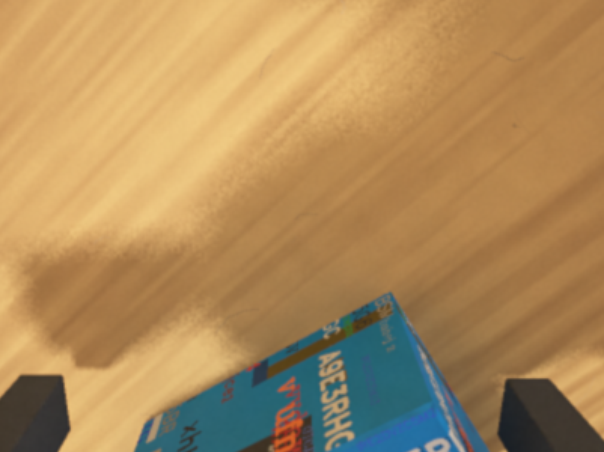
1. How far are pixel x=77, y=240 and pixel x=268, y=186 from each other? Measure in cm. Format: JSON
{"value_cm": 4.8}
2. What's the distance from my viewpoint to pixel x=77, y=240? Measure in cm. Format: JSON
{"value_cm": 13.4}
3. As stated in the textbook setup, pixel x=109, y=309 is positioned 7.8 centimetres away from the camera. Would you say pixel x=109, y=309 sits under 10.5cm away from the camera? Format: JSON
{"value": true}
